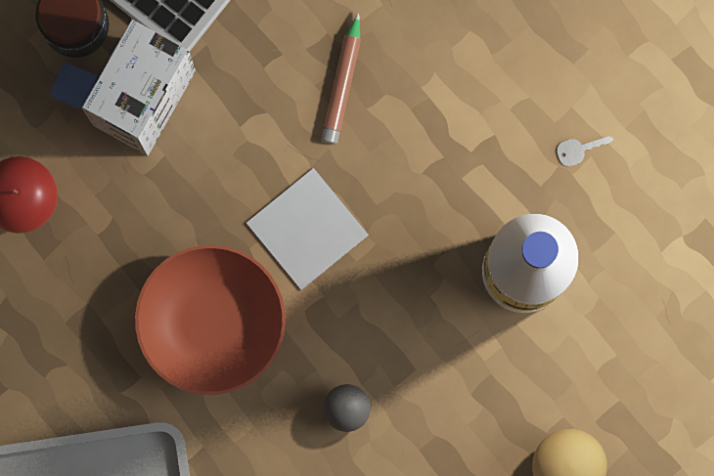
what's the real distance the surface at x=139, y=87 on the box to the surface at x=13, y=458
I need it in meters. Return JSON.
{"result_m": 0.38}
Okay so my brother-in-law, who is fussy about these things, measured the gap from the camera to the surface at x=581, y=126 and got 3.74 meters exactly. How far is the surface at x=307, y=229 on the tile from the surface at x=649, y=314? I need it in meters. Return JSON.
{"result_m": 0.33}
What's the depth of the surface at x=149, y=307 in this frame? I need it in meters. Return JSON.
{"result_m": 3.7}
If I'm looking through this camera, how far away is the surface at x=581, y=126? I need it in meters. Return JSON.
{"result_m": 3.74}
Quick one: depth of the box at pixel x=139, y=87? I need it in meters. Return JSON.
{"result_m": 3.57}
